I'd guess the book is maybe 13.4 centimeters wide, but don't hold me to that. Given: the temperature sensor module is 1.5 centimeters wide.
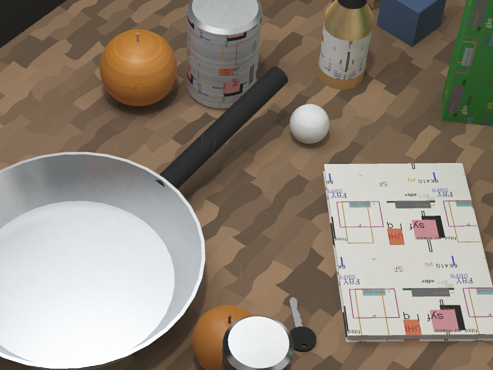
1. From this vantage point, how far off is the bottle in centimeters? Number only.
114.5
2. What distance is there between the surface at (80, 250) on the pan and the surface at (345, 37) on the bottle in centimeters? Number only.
34.8
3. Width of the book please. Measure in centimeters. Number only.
14
